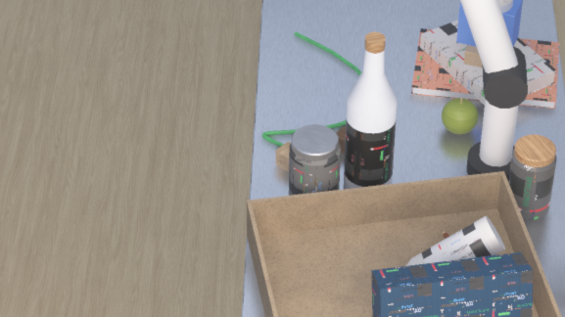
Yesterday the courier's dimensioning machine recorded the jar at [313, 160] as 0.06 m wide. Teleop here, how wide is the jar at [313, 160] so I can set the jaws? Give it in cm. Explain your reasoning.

True size ≈ 6.0 cm, as given
So the width is 6.0 cm.
